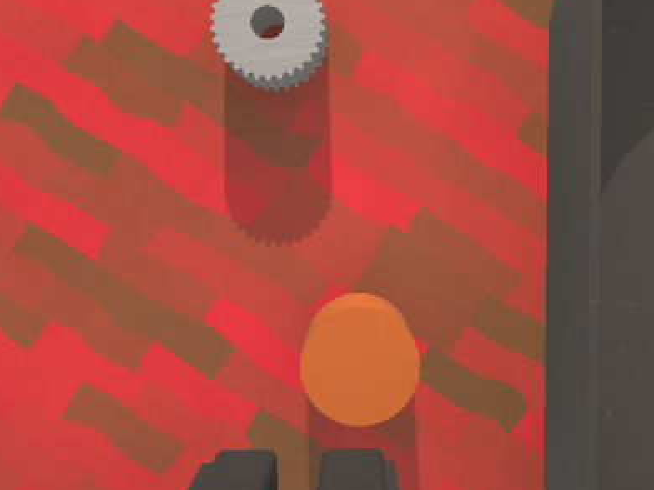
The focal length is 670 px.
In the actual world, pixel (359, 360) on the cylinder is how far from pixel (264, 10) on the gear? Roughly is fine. 10 cm
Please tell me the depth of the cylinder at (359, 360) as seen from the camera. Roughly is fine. 18 cm
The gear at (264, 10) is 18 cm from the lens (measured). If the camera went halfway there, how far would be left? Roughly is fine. 9 cm
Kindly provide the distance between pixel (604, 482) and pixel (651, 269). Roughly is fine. 7 cm
